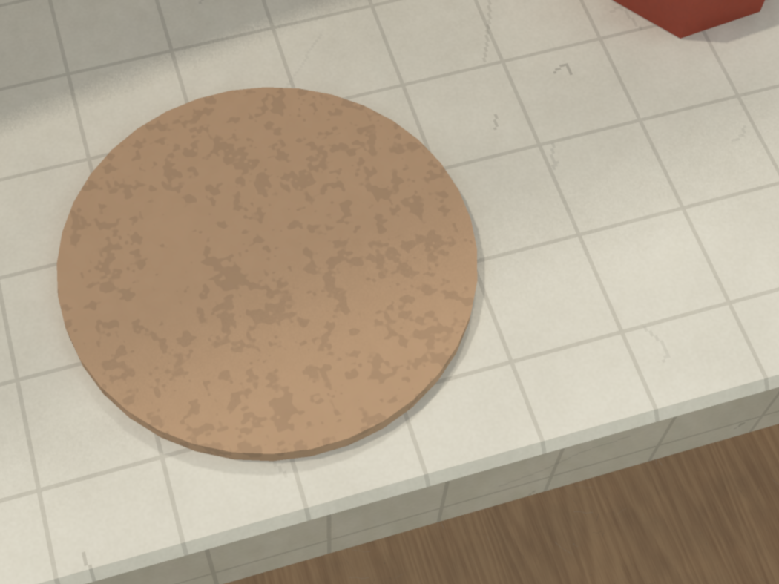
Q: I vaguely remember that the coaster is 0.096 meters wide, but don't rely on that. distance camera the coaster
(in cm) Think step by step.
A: Real size: about 8.9 cm
Opposite edges: (57, 273), (476, 273)
Apparent size = 476 - 57 = 419 px
Focal length: about 1310 px
Depth = focal length * real size / apparent size = 1310 * 8.9 / 419 = 27.8 cm
